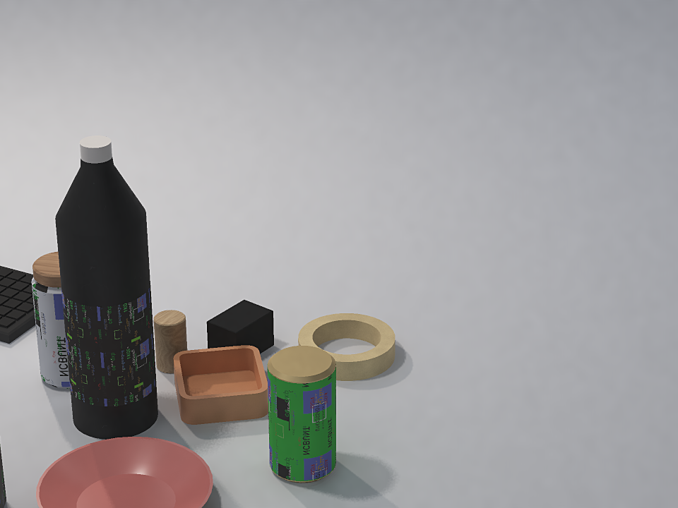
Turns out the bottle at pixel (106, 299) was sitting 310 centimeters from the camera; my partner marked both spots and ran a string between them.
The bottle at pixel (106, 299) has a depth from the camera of 310 centimeters.
